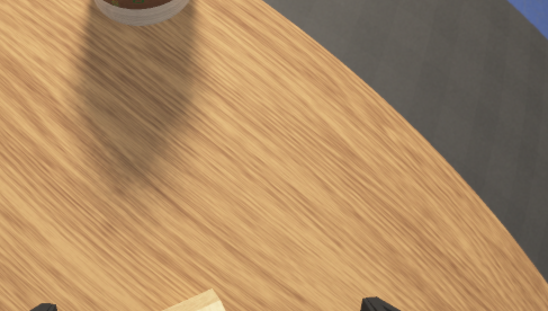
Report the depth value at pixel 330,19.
About 20 centimeters.
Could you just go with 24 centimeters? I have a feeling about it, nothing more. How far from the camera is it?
About 20 centimeters.
